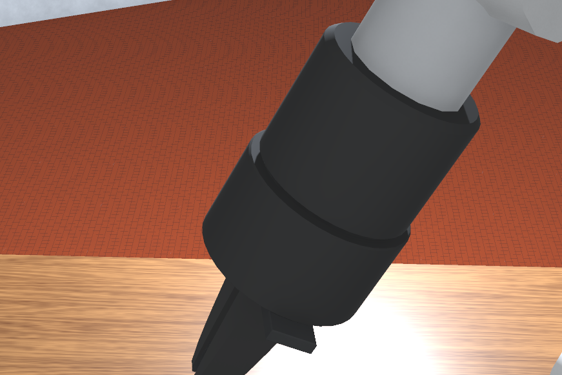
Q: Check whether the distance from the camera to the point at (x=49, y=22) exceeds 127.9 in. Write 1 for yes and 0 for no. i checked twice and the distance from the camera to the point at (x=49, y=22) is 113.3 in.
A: 0
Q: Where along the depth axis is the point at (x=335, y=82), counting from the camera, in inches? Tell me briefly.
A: 12.5 in from the camera.
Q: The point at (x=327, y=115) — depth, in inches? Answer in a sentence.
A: It's 12.6 in away.
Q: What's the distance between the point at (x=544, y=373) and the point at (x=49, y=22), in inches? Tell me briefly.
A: 90.1 in
